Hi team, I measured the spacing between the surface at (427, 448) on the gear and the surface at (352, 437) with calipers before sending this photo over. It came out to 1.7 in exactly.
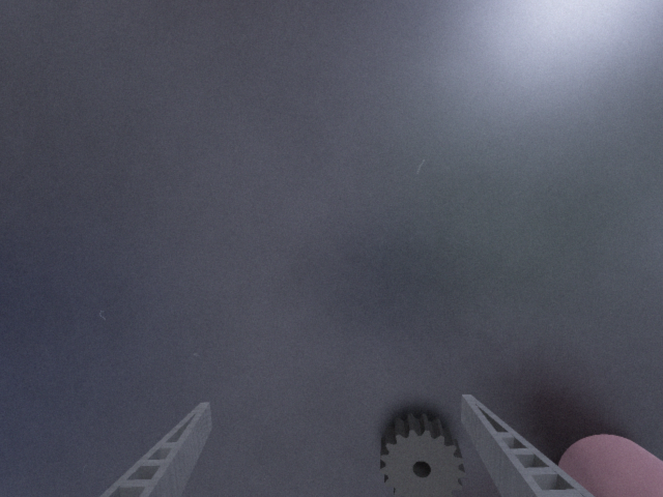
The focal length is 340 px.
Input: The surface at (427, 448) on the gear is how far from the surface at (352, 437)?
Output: 1.7 in
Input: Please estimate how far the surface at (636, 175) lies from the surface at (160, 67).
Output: about 10 in
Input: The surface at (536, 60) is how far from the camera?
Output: about 6.4 in
